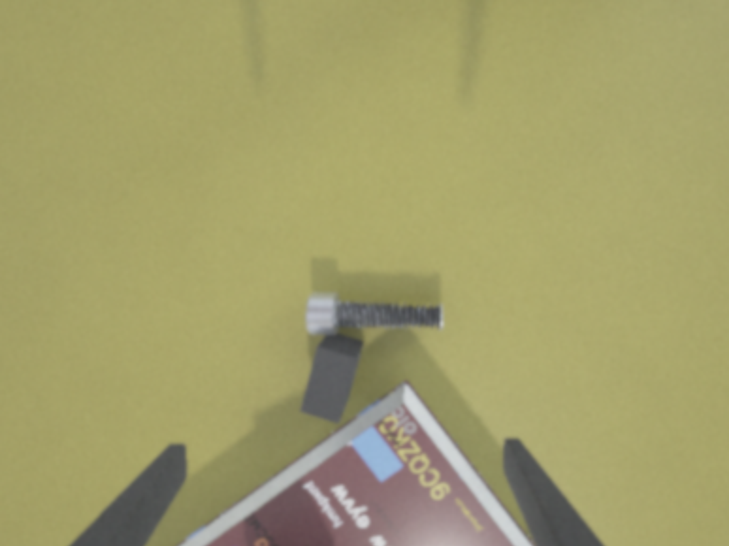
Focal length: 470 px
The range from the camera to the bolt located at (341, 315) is 27.1 centimetres.
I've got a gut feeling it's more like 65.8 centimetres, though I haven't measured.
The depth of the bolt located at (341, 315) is 27.1 centimetres.
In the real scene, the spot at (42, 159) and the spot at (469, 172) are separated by 27.2 centimetres, point to point.
